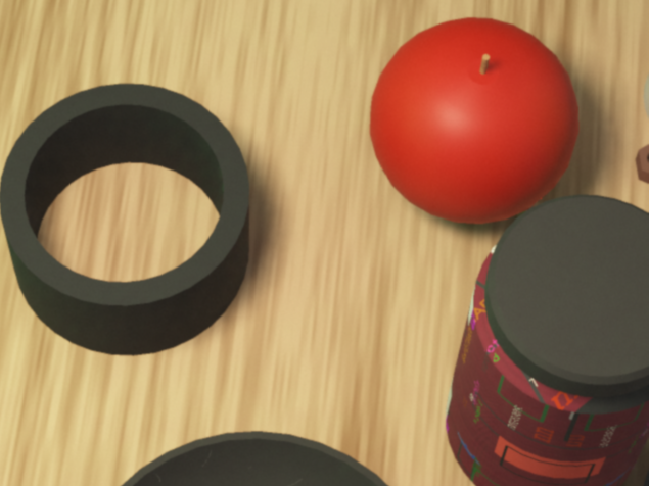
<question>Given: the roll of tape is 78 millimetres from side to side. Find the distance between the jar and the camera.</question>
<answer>The depth is 512 millimetres.</answer>
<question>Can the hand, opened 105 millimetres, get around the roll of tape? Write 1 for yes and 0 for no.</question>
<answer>1</answer>
